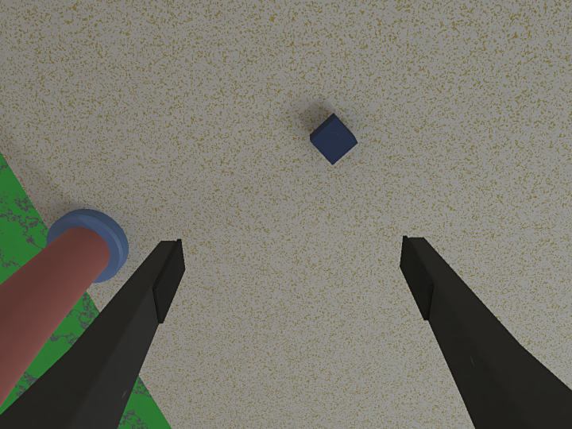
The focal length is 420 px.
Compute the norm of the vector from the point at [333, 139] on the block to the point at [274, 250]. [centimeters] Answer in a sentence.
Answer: From the point at [333, 139] on the block to the point at [274, 250] it is 15.7cm.
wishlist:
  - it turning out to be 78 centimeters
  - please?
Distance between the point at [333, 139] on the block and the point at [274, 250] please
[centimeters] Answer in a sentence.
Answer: In the real scene, the point at [333, 139] on the block and the point at [274, 250] are separated by 15.7cm, point to point.
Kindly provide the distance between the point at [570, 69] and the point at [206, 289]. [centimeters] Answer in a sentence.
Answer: The 3D distance between the point at [570, 69] and the point at [206, 289] comes to 45.5cm.
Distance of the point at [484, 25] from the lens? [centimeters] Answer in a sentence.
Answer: Relative to the camera, the point at [484, 25] sits at a depth of 40.1cm.
